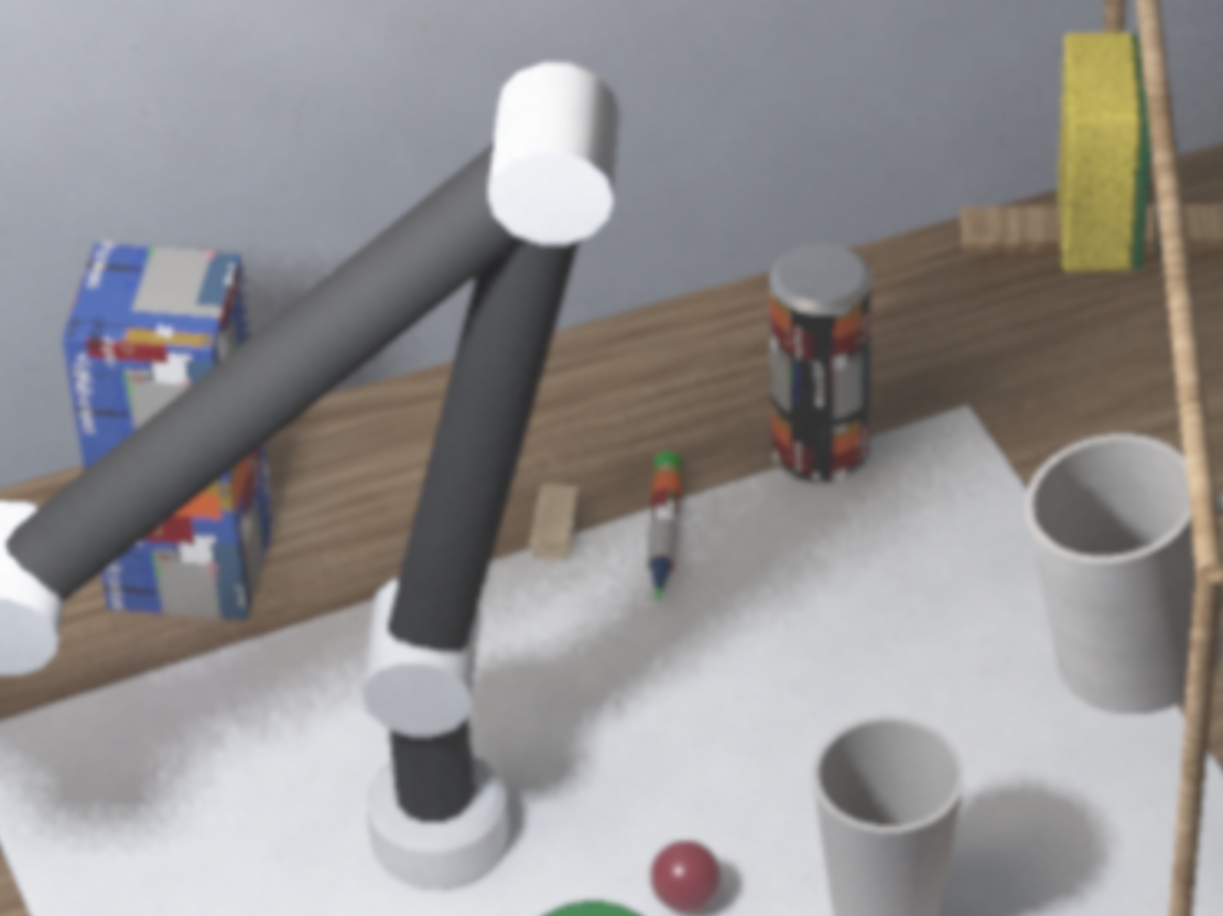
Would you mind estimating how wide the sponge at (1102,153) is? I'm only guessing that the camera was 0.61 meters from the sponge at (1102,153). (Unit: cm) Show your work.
Depth ≈ 218.8 cm
Opposite edges: (1059, 152), (1148, 152)
Size in the image = 1148 - 1059 = 89 px
Focal length ≈ 4420 px
Physical size = depth × size in the image / focal length = 218.8 × 89 / 4420 = 4.4 cm
